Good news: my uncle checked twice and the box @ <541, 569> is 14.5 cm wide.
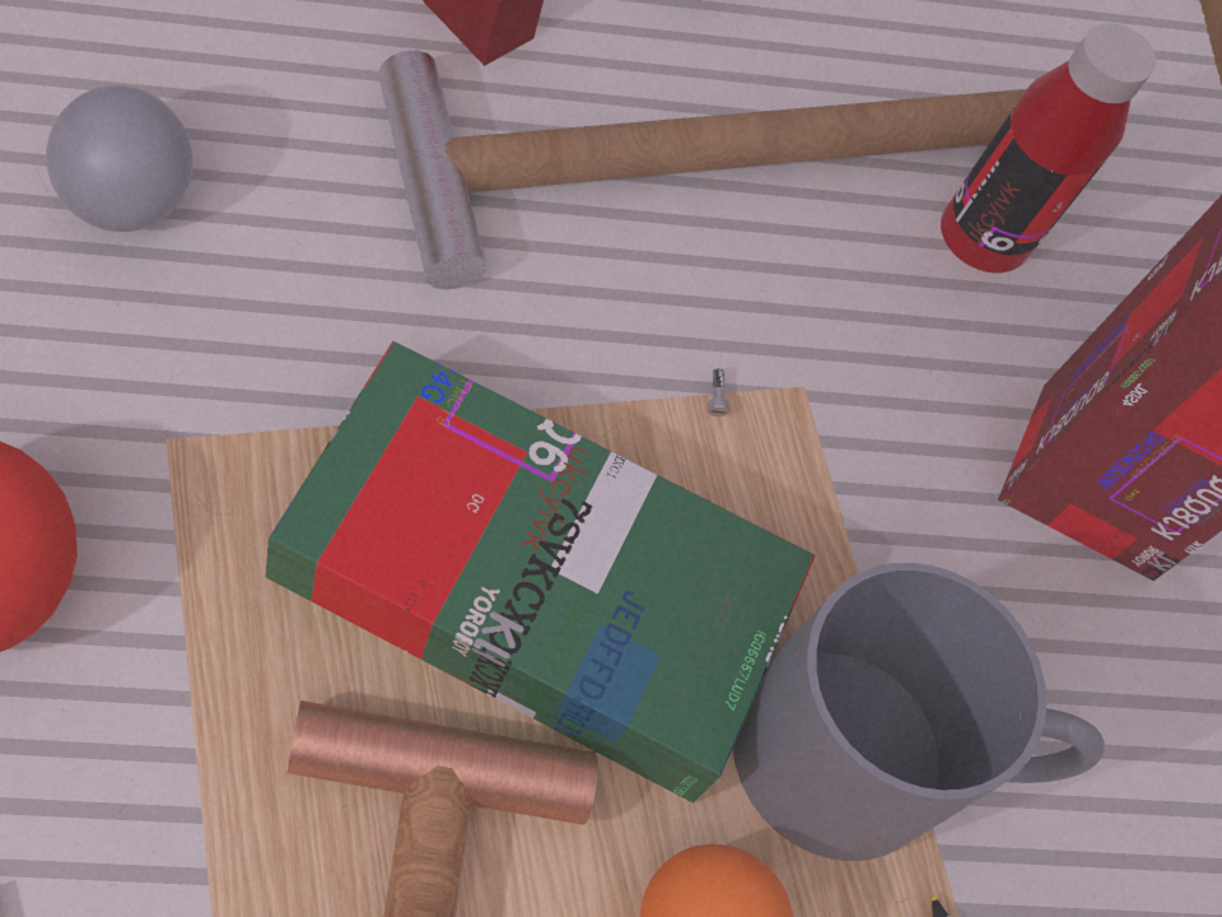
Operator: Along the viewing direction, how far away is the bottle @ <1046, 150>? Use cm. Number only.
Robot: 92.2
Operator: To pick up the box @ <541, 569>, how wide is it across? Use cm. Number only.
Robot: 14.5
